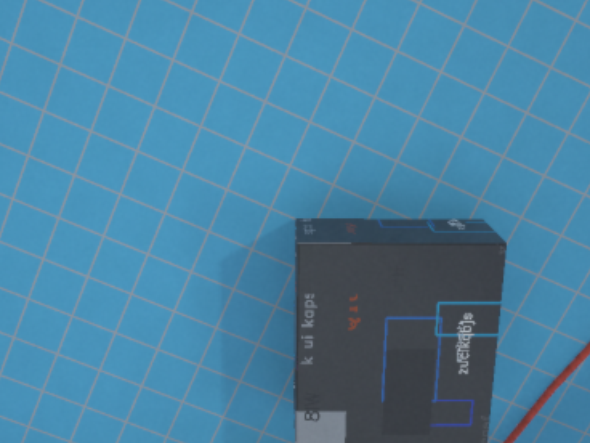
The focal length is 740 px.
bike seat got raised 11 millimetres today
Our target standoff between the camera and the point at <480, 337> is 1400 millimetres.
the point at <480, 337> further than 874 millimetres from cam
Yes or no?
no
